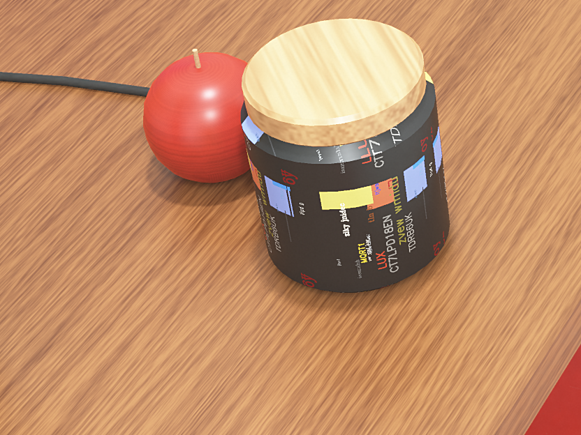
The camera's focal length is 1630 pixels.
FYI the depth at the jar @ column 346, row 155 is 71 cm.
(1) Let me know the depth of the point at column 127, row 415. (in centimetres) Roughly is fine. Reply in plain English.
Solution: 73 cm from the camera.
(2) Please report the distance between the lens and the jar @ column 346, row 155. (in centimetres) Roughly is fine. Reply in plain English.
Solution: You said it's 71 cm.
